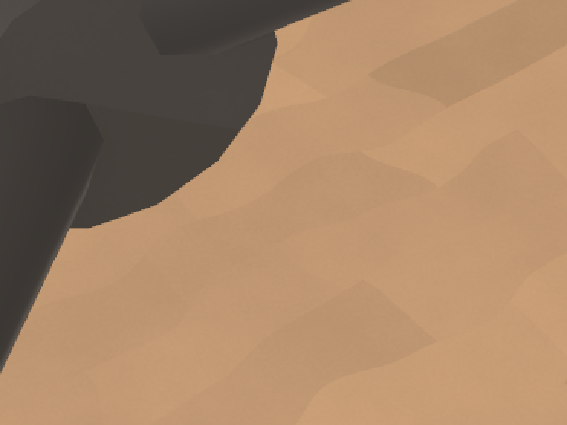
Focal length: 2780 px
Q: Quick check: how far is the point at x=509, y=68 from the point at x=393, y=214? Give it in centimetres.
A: 6.1
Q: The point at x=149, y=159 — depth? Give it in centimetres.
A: 42.5
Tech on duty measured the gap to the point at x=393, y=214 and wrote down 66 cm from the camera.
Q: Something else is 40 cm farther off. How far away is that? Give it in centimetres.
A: 106
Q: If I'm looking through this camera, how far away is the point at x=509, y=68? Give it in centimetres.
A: 69.8
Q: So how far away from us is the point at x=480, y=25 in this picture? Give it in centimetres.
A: 70.9
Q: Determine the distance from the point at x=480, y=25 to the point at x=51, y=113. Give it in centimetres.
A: 31.6
